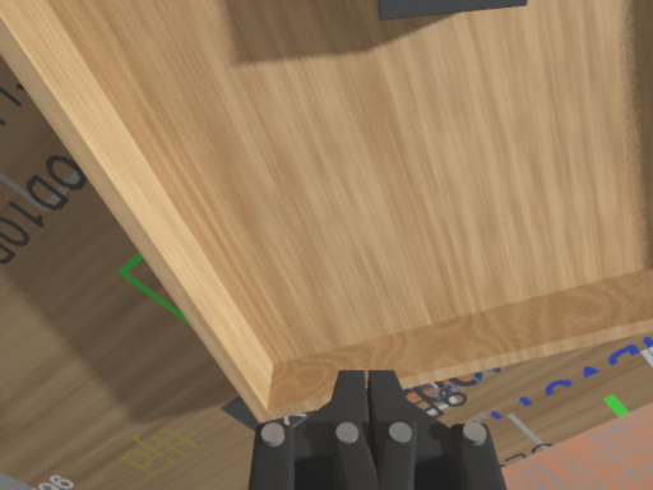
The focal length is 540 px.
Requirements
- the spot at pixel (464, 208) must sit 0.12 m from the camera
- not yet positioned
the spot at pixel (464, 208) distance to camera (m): 0.171
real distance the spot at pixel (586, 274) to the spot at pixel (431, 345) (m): 0.057
